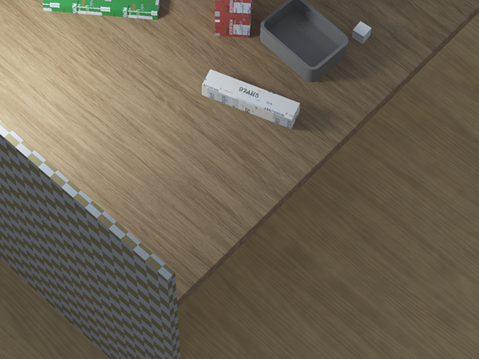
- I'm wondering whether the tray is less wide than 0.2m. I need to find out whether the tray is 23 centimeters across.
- Yes
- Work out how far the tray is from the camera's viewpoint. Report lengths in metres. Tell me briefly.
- It's about 3.07m away.
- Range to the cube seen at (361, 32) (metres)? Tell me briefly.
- Maybe 3.05m.
